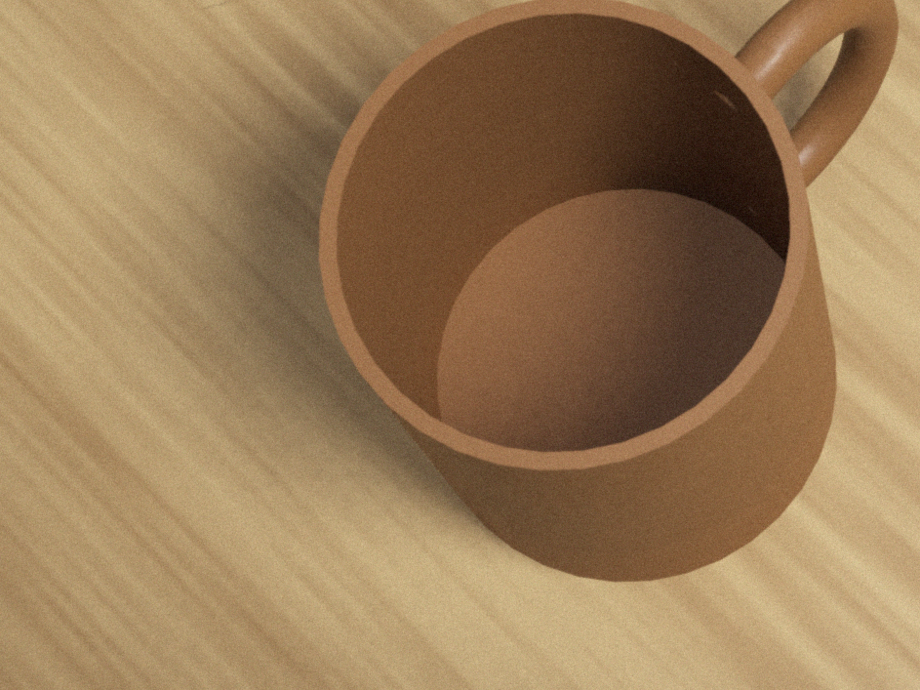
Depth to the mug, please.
about 23.6 inches

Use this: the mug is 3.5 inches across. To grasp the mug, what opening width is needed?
3.5 inches

